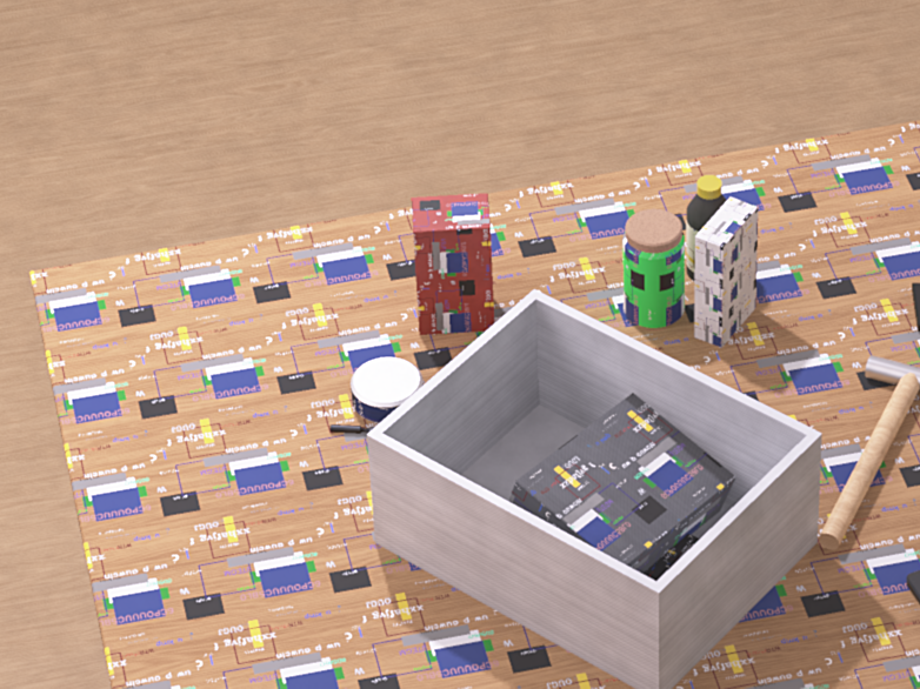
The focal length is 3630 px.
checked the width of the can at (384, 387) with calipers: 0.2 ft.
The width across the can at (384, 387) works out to 0.2 ft.
